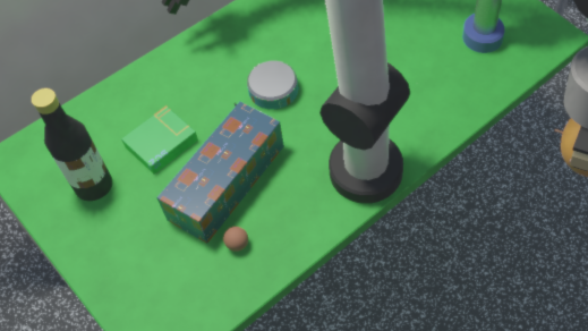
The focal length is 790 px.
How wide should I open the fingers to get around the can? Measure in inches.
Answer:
3.3 inches, roughly.
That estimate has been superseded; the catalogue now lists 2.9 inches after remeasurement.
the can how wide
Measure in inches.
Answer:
2.9 inches, as you mentioned.
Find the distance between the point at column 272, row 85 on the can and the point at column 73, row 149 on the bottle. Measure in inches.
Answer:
It comes to 11.8 inches.
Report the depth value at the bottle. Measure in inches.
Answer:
38.8 inches.
